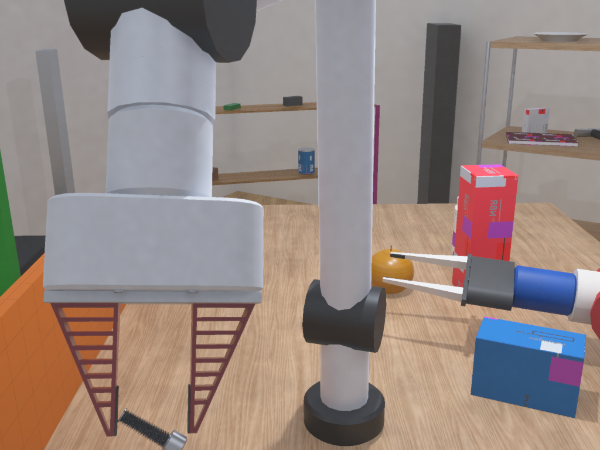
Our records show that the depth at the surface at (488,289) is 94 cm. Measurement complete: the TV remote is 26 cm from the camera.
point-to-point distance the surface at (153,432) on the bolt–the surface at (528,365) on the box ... 62.2 cm
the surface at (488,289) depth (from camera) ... 94 cm
